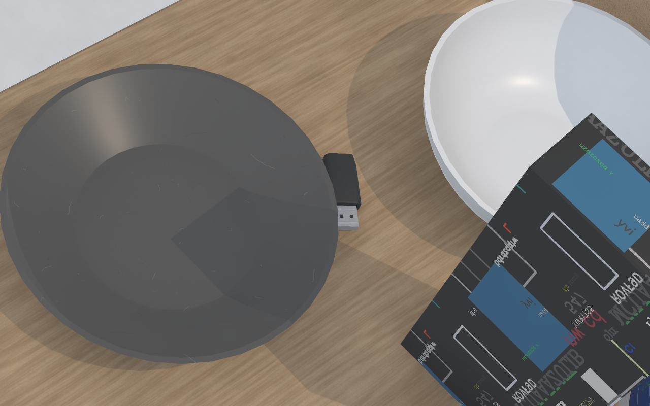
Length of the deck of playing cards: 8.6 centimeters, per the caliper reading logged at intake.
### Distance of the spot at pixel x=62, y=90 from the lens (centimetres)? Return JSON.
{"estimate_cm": 66.5}

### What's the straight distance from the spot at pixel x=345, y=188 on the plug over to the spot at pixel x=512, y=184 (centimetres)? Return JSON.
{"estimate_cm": 9.5}

